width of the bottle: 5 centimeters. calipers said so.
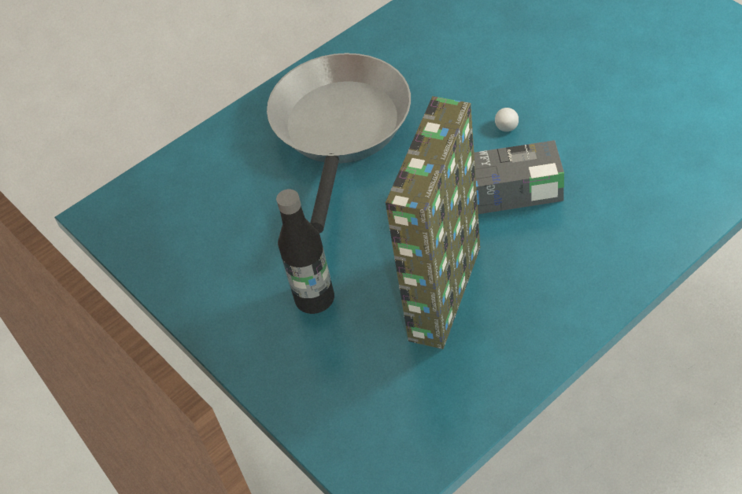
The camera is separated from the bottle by 137 centimeters.
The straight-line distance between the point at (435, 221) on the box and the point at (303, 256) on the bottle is 21 centimeters.
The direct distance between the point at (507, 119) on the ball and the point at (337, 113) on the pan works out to 26 centimeters.
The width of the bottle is 5 centimeters.
